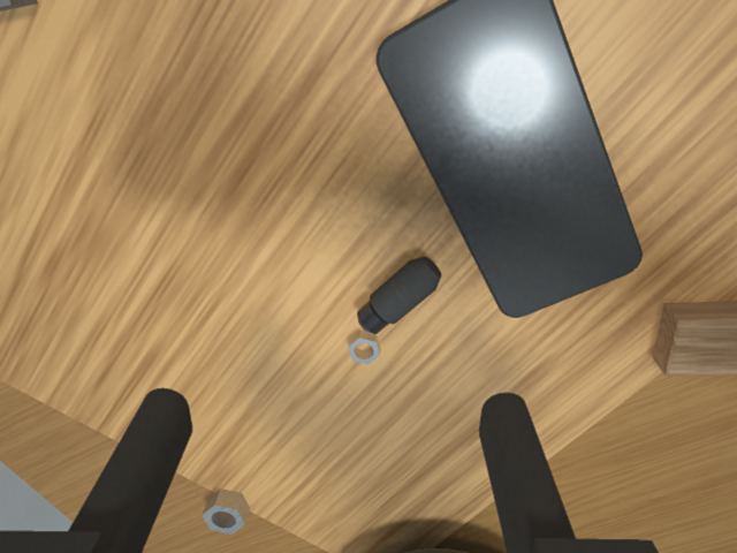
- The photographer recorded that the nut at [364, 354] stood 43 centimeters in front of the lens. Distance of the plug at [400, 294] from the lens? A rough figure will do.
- 38 centimeters
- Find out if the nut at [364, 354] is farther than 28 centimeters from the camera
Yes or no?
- yes
